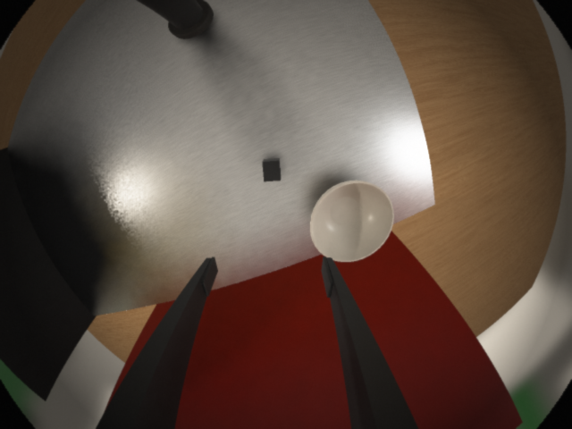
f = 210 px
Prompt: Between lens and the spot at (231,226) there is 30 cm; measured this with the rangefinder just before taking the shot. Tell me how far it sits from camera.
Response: 30 cm.

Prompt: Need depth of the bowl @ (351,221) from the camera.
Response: 29.6 cm.

